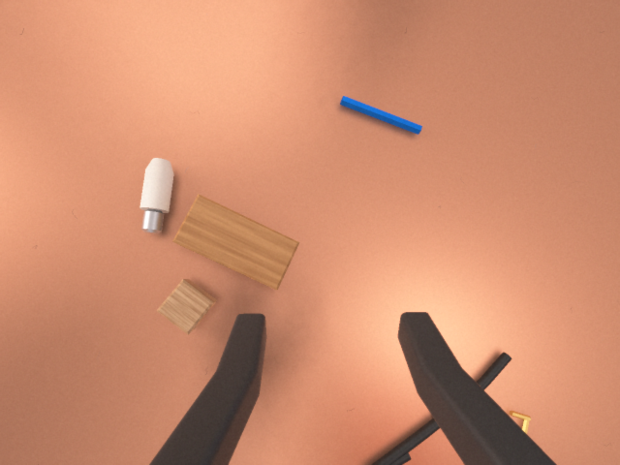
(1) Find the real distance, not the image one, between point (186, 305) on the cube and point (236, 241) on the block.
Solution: 0.045m
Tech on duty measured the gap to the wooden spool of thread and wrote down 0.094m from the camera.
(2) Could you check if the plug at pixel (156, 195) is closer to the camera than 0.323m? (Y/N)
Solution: Y
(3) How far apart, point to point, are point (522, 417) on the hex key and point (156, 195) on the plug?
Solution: 0.28m
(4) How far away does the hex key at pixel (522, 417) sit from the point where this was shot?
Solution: 0.24m
